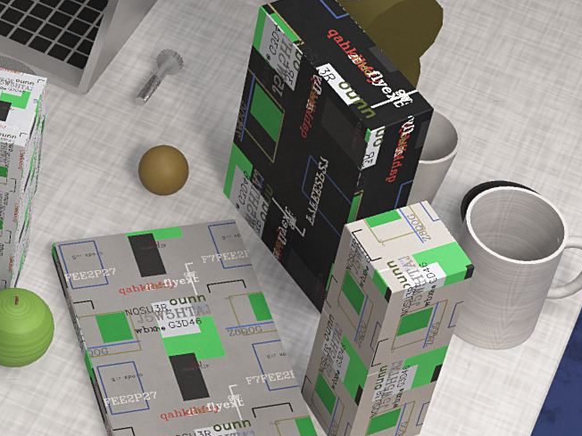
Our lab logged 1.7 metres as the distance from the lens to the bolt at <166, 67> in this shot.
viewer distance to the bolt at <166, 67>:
1.7 metres
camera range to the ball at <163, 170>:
1.6 metres
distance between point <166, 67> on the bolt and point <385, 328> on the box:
0.4 metres
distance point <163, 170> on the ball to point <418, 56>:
0.2 metres
